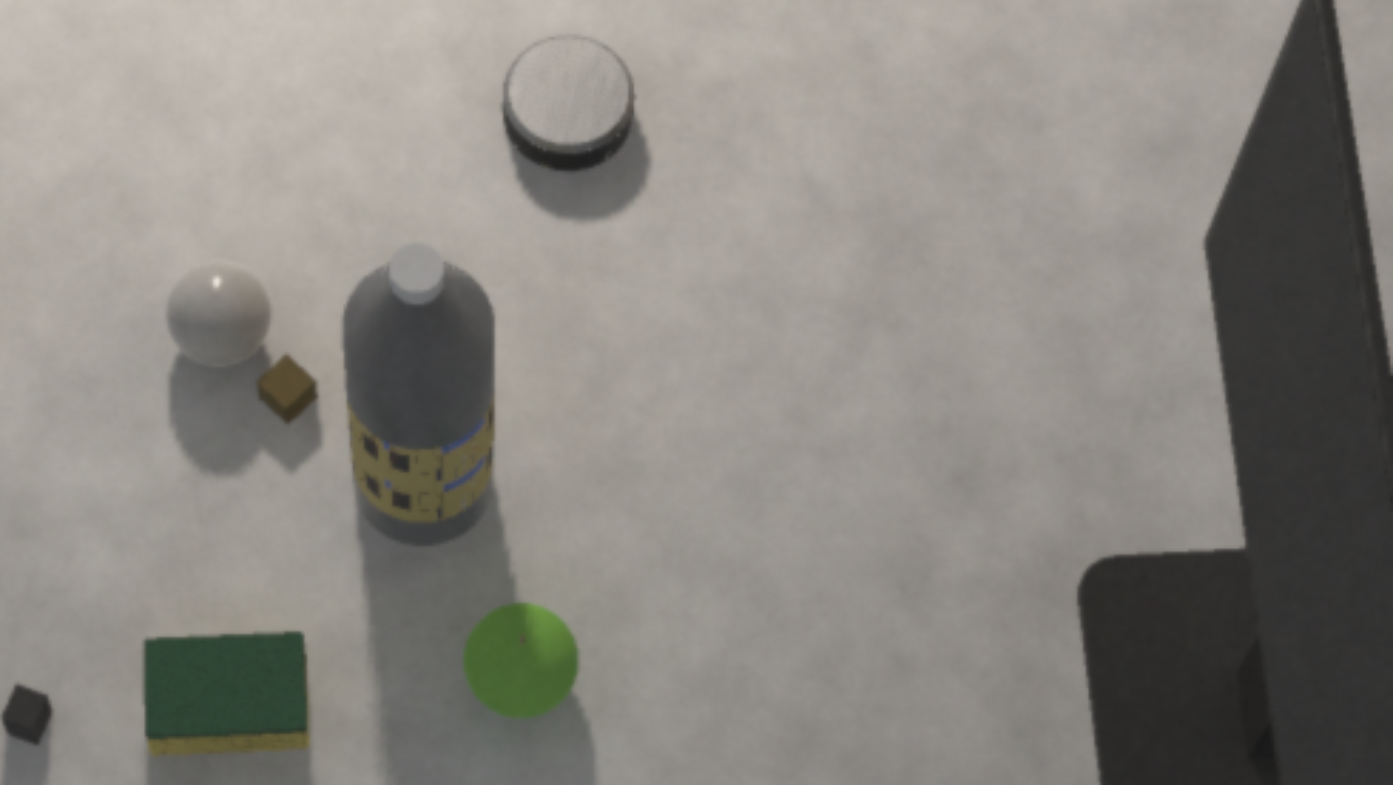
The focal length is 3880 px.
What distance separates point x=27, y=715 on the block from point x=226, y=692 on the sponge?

0.12 m.

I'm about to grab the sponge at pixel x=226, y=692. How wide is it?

0.1 m.

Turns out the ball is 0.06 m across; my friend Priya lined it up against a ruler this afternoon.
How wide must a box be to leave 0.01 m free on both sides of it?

0.08 m.

